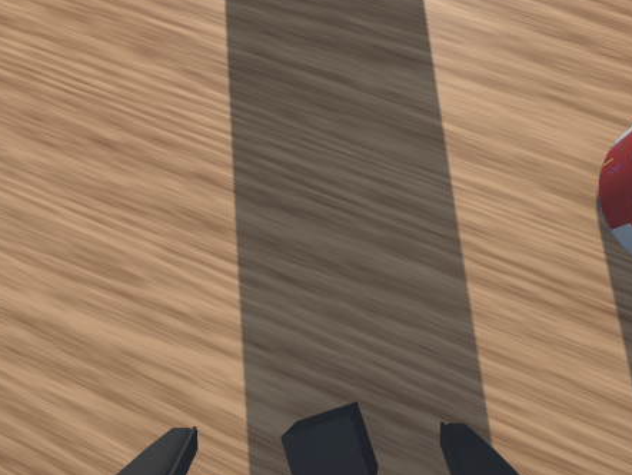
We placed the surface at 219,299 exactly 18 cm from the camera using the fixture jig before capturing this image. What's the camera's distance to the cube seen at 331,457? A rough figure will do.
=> 15 cm
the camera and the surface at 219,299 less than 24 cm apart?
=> yes
